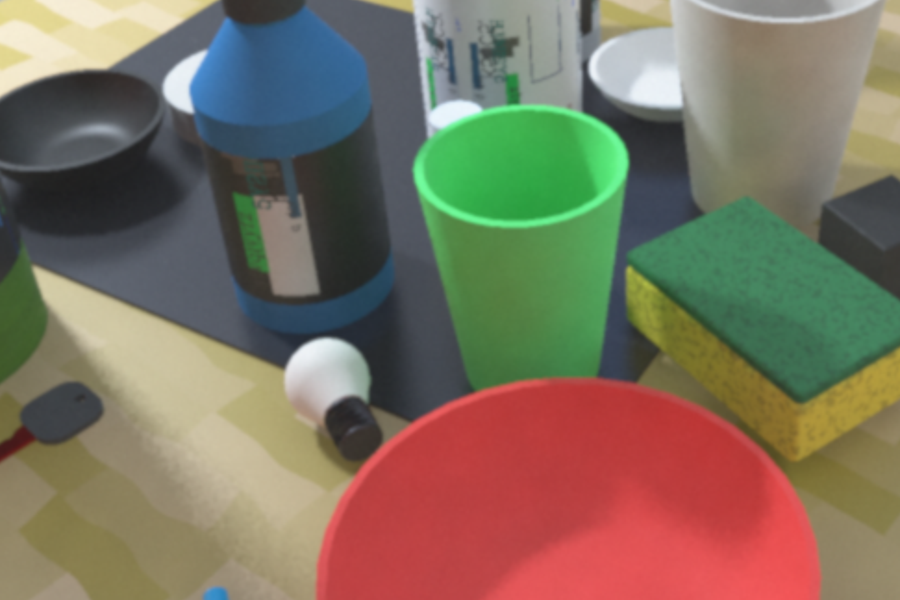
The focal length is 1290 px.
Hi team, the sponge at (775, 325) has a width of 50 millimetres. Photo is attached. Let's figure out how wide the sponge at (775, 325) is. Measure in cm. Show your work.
Real span ≈ 5.0 cm, as given
There's nothing to calculate: the width is 5.0 cm.
